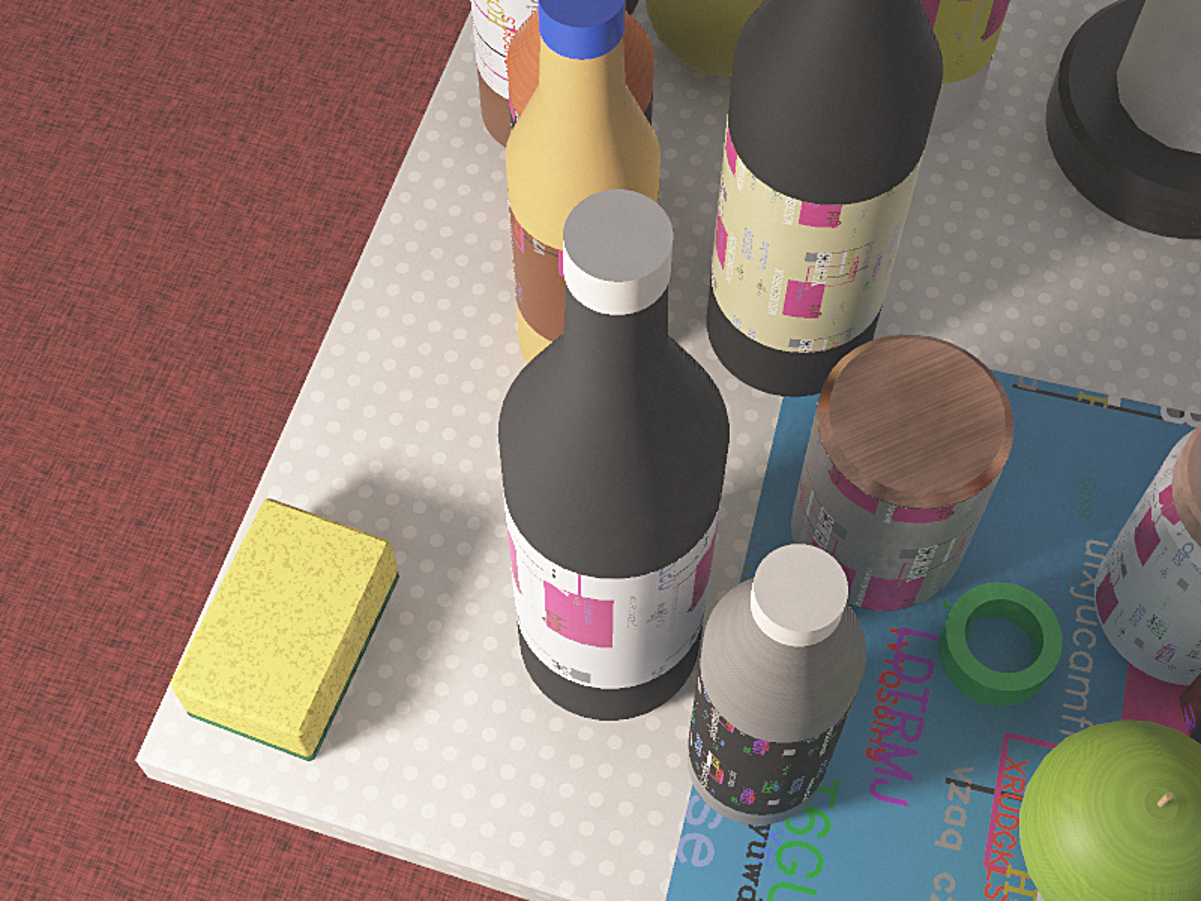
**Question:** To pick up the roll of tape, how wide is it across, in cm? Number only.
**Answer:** 4.6

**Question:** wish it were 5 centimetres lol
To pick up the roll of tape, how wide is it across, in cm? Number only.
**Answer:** 4.6

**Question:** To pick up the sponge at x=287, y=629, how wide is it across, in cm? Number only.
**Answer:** 6.4

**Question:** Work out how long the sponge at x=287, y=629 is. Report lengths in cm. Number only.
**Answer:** 9.3

